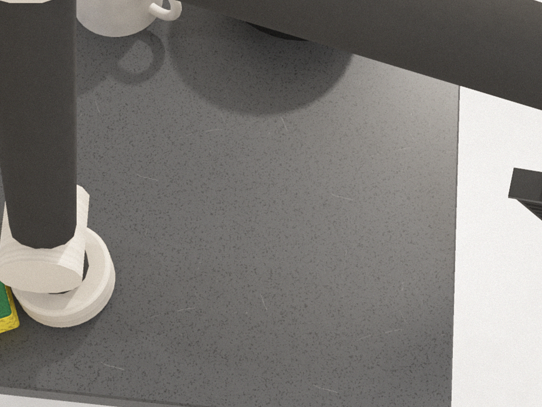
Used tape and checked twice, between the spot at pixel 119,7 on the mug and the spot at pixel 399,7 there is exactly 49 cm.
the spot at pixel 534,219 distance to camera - 164.4 cm
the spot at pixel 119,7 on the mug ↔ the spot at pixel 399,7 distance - 49 cm
